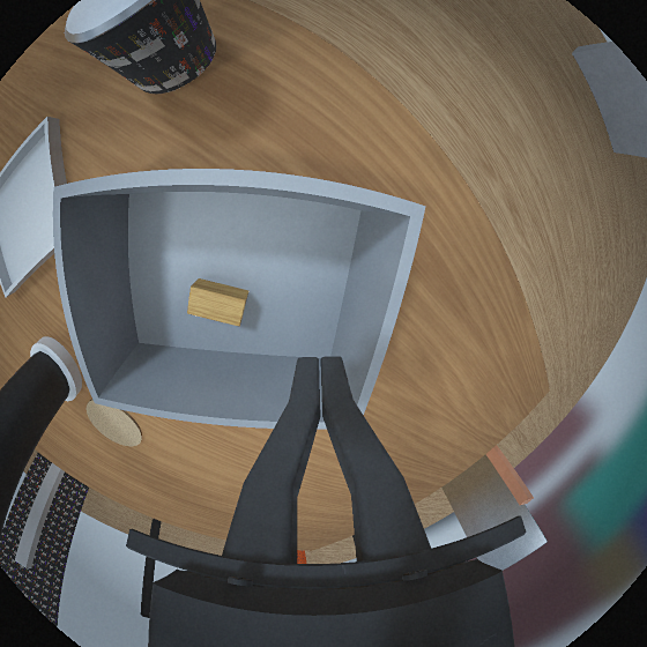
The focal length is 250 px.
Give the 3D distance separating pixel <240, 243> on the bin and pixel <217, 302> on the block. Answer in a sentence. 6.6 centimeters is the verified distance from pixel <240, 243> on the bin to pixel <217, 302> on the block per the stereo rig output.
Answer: I get 6.6 centimeters.
